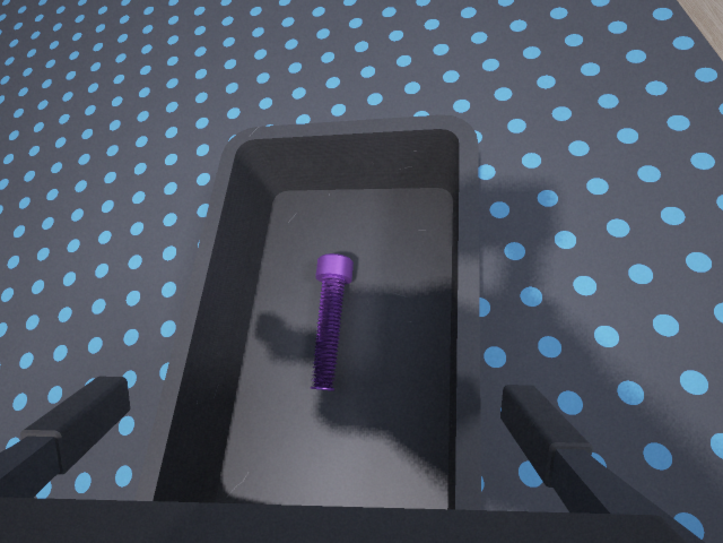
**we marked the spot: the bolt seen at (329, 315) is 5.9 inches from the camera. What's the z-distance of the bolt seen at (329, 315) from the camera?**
5.9 inches

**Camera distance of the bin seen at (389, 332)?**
6.1 inches

